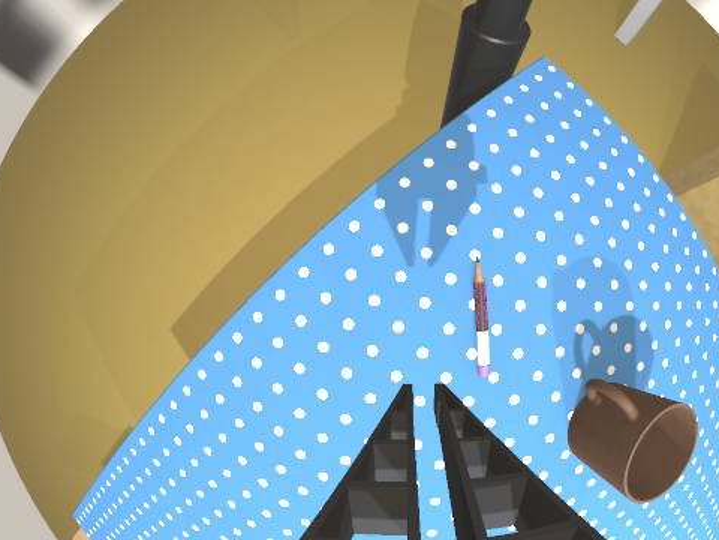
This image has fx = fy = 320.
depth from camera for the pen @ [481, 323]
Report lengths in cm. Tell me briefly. I'd estimate 25.1 cm.
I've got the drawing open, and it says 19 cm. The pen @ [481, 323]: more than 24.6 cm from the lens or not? No
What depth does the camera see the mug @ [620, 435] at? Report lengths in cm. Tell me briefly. It's 12 cm away.
